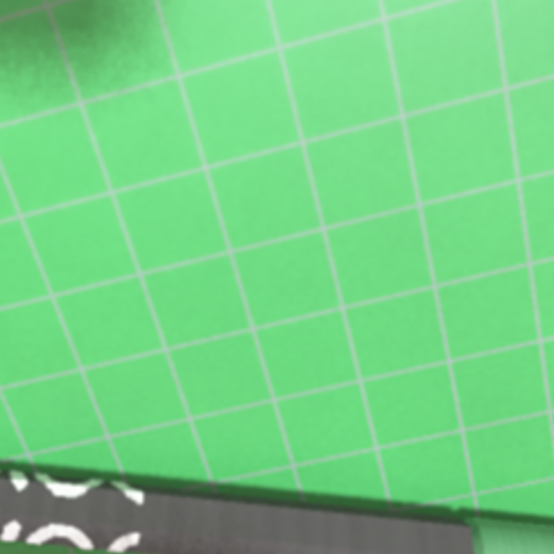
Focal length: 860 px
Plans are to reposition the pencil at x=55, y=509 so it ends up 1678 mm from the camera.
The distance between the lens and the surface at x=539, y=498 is 116 mm.
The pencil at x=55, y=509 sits 101 mm from the camera.
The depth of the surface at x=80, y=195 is 89 mm.
